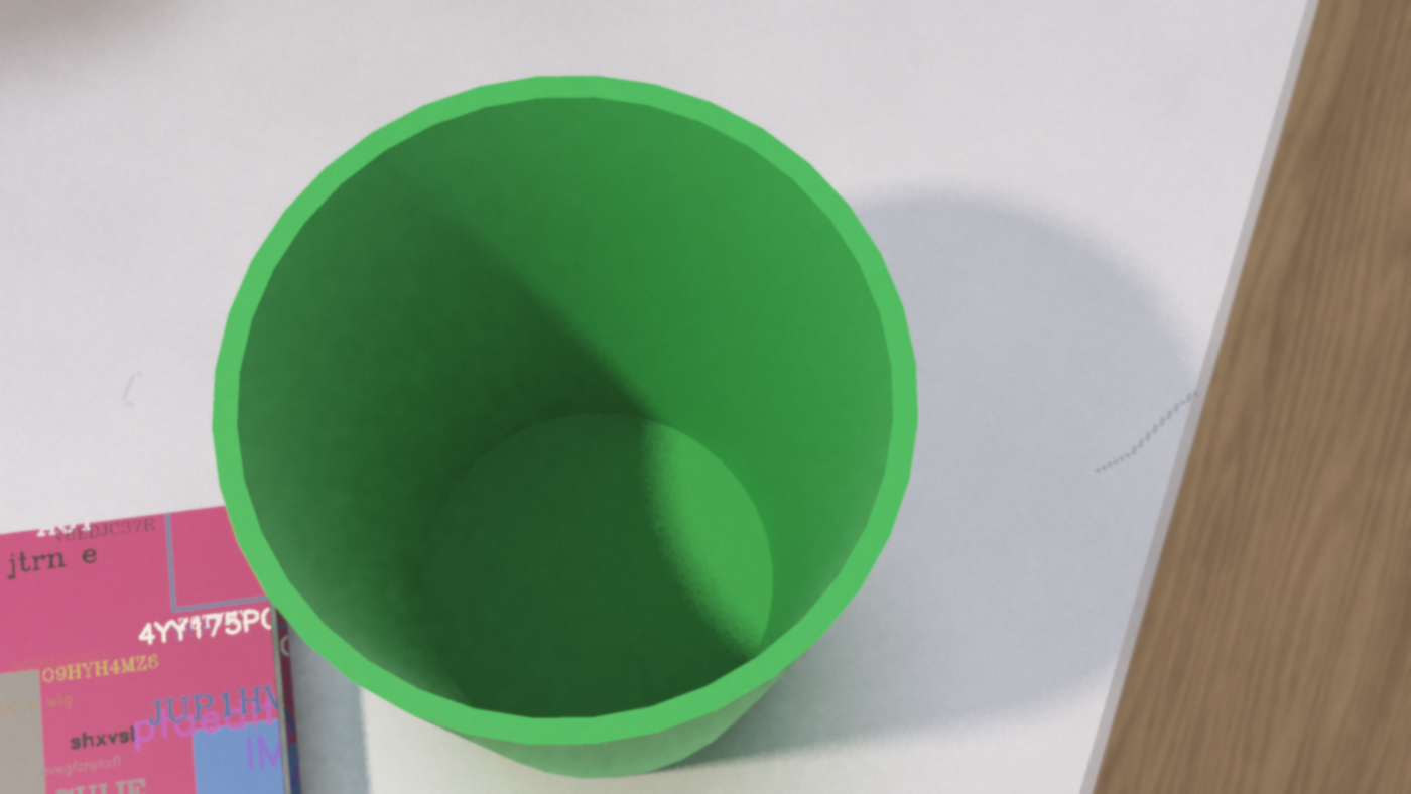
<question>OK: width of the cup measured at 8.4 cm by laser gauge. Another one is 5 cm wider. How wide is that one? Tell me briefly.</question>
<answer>Going by the figure you gave, it's 13.4 cm.</answer>
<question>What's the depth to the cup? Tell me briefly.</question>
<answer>The camera is 40.4 cm from the cup.</answer>
